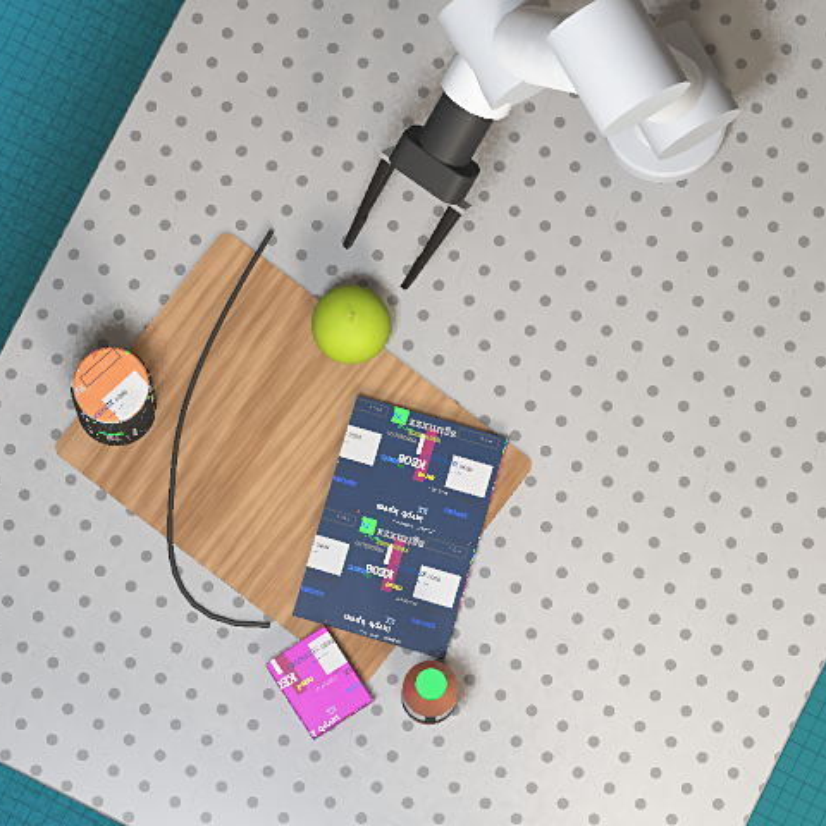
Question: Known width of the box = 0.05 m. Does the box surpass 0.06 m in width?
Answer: no

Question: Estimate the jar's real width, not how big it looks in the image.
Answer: 0.06 m

